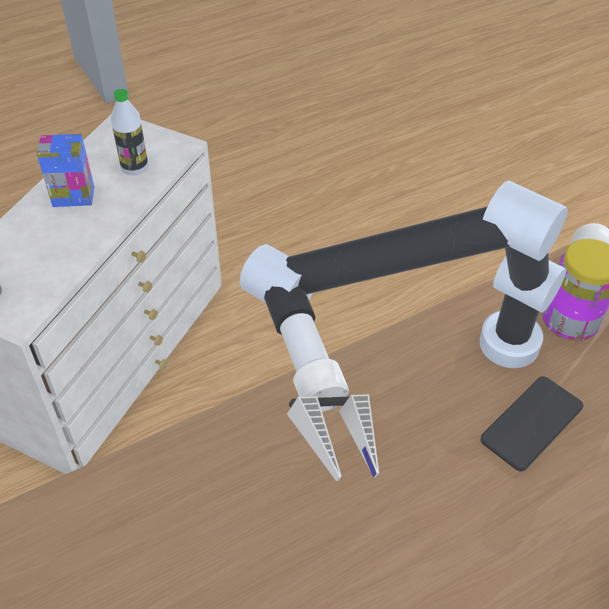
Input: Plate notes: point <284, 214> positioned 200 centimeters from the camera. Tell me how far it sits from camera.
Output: 200 centimeters
